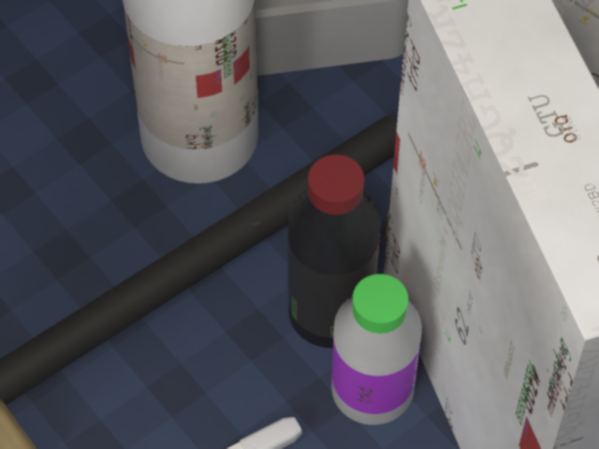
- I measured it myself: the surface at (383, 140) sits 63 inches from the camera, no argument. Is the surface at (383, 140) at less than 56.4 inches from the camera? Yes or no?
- no
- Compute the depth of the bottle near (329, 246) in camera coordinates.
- 55.3 inches
